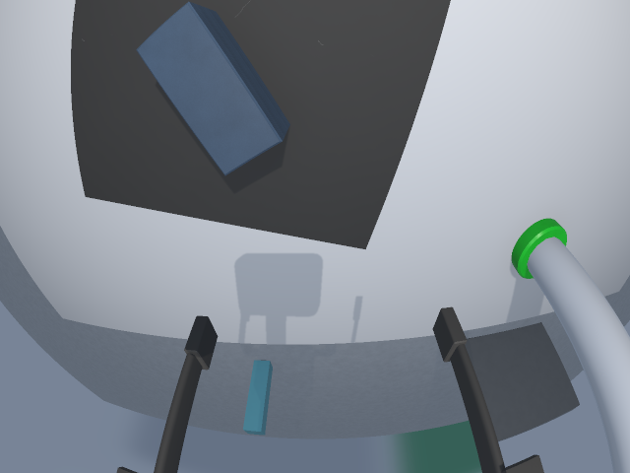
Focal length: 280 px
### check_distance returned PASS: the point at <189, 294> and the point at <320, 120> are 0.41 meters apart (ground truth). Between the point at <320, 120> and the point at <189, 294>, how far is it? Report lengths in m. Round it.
That's given as 0.41 meters.

